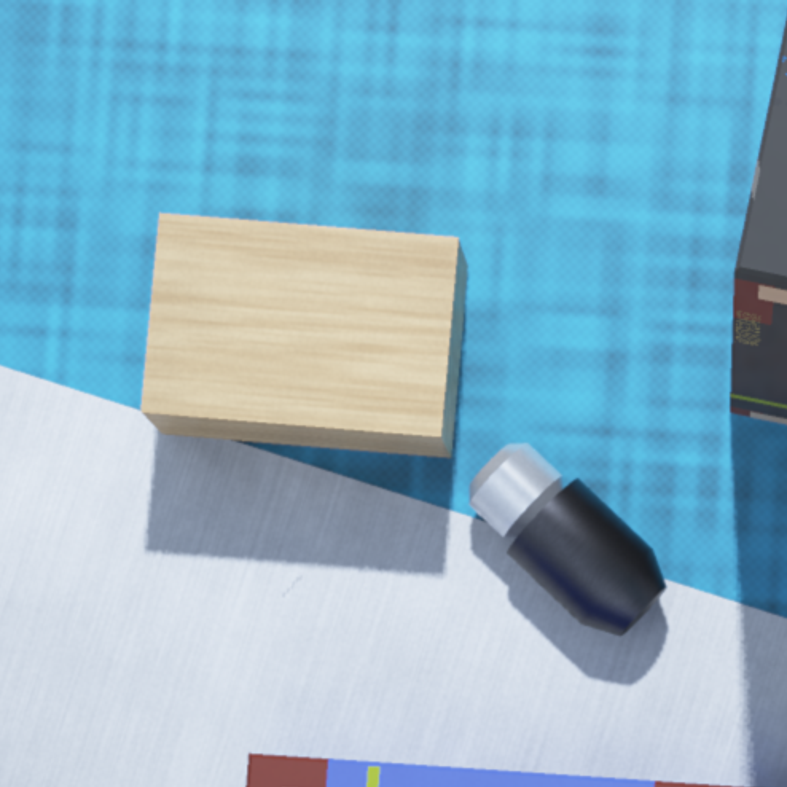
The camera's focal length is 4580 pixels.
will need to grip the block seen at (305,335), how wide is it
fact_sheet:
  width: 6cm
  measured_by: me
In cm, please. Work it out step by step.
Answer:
Physical size ≈ 6.0 cm (given)
So the width is 6.0 cm.
